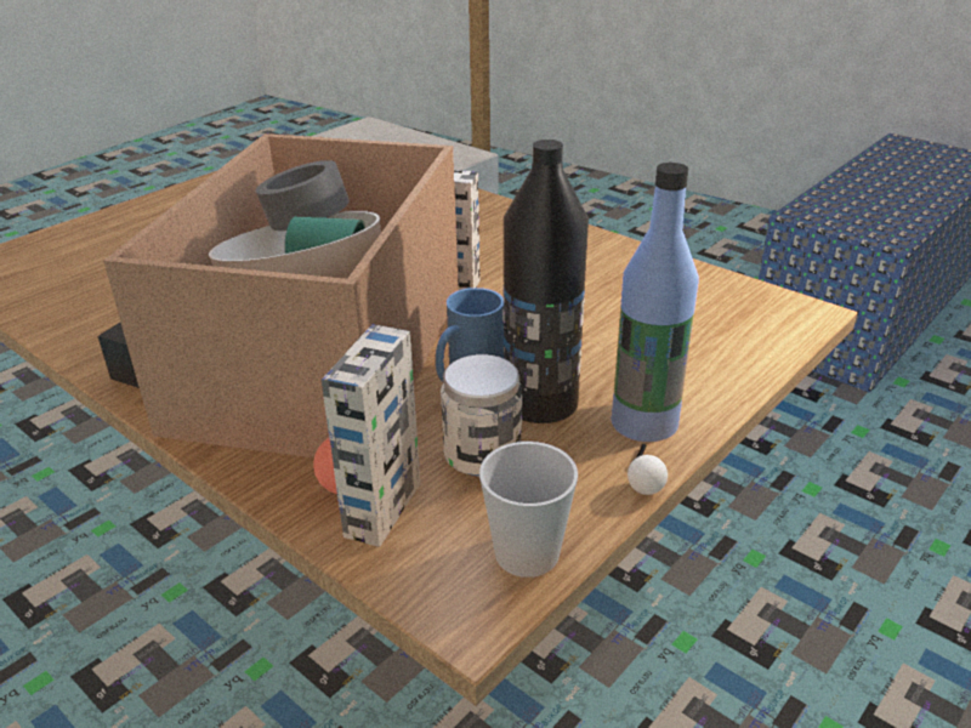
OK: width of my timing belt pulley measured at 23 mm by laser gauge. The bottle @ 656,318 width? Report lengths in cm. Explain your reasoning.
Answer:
Distance from the camera ≈ 88.7 cm
Endpoints: (622, 298), (694, 305)
Span in pixels = sqrt((694 - 622)^2 + (305 - 298)^2) = 72 px
Focal length ≈ 880 px
Physical span = distance from the camera * span in pixels / focal length = 88.7 * 72 / 880 = 7.3 cm
